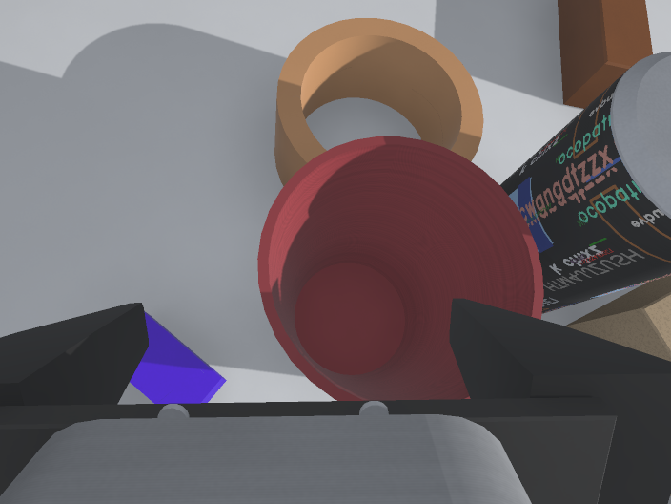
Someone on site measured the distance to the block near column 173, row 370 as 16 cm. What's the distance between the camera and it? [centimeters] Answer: 16 cm
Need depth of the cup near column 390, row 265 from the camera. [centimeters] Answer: about 19.4 cm
